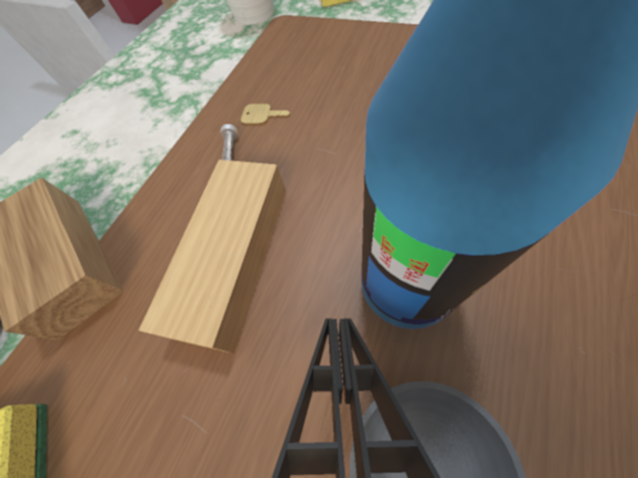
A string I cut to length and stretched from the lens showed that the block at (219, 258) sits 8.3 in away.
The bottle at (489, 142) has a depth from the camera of 2.5 in.
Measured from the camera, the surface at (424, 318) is 6.9 in away.
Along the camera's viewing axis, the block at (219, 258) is 8.3 in out.
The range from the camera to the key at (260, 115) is 13 in.
